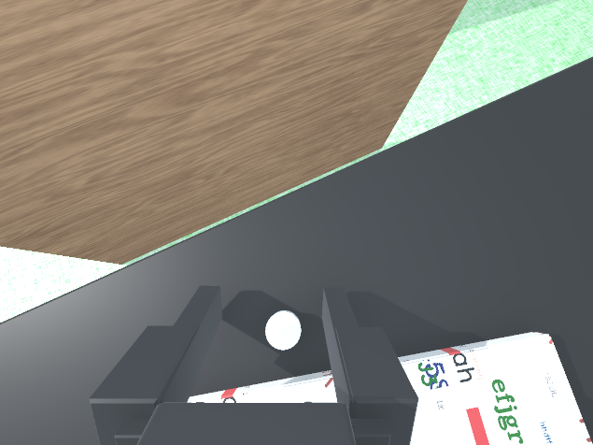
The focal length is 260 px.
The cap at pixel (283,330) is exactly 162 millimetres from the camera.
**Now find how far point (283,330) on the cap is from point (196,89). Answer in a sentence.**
I get 441 millimetres.

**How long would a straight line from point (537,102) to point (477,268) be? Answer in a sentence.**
I get 154 millimetres.

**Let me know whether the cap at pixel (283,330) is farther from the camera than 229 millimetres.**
no

